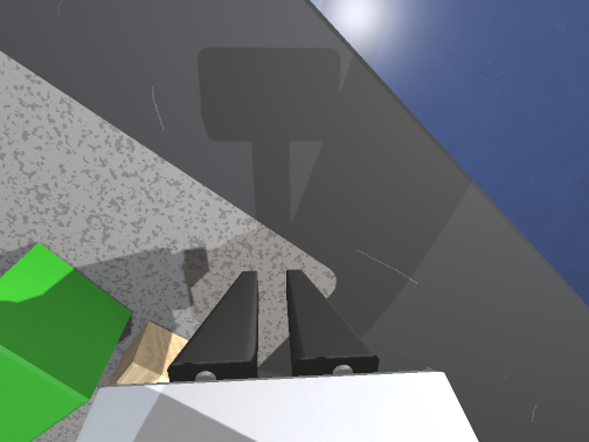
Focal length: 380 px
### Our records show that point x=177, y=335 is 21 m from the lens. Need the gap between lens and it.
21 m can't be right. It looks like about 21.4 centimeters.

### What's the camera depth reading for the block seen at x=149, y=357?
Roughly 18.9 centimeters

